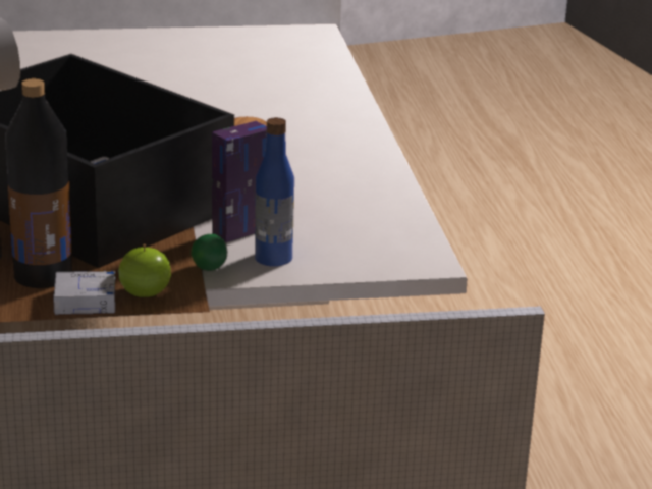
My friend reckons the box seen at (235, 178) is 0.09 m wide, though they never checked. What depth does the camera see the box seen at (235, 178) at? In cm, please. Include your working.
Real size ≈ 6.8 cm
Opposite edges: (212, 181), (255, 181)
Size in pixels = 255 - 212 = 43 px
Focal length ≈ 1560 px
Distance = focal length × real size / size in pixels = 1560 × 6.8 / 43 = 246.7 cm
